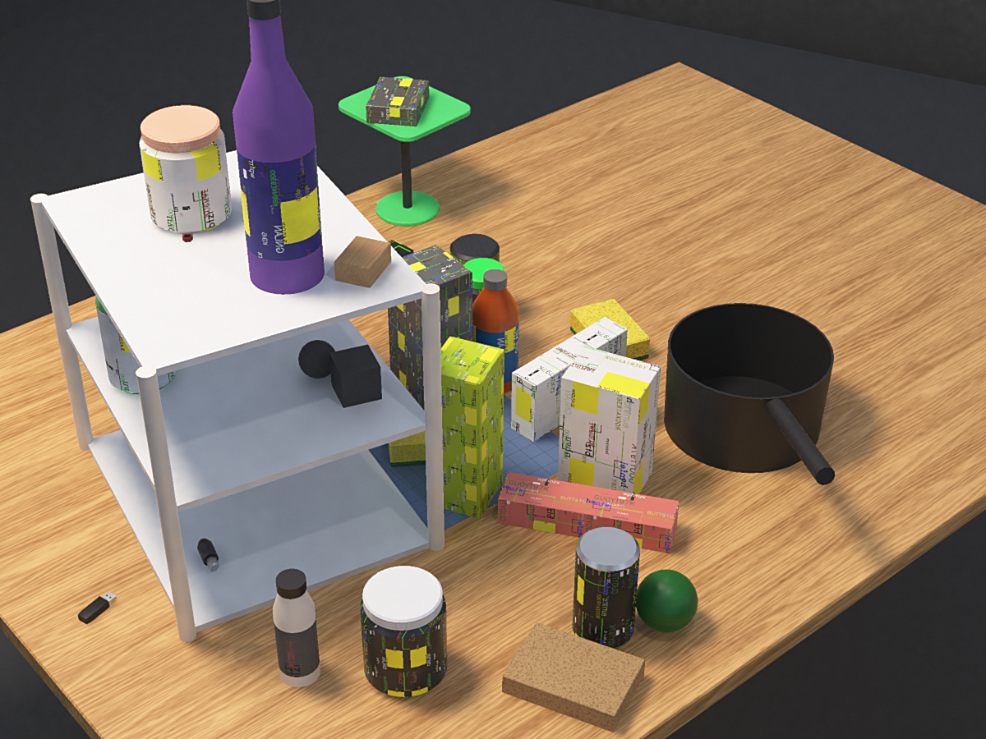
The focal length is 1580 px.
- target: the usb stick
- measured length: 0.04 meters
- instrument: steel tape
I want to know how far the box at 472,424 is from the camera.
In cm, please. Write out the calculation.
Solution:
Actual size ≈ 21.0 cm
Edges: (470, 515), (472, 341)
Size in pixels = sqrt((472 - 470)^2 + (515 - 341)^2) = 174 px
Depth = focal length * actual size / size in pixels = 1580 * 21.0 / 174 = 190.7 cm
